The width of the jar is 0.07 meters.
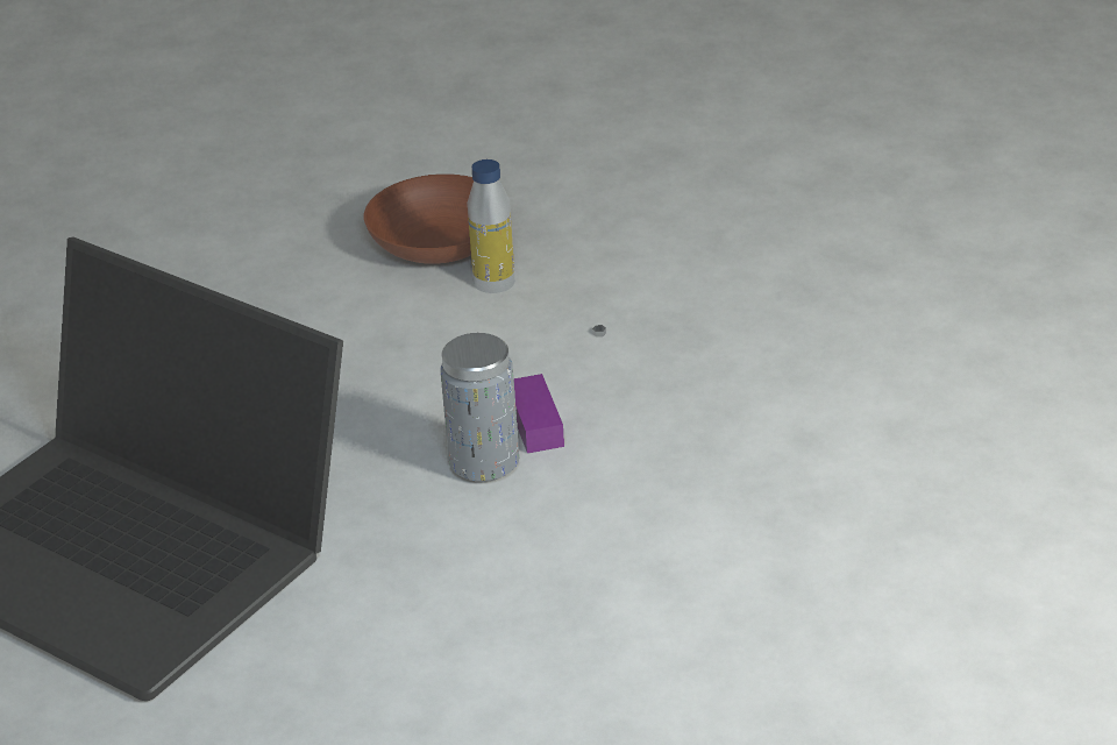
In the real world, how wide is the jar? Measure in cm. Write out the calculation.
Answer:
Real size ≈ 7.0 cm, as given
No estimate is needed, so the answer is 7.0 cm.
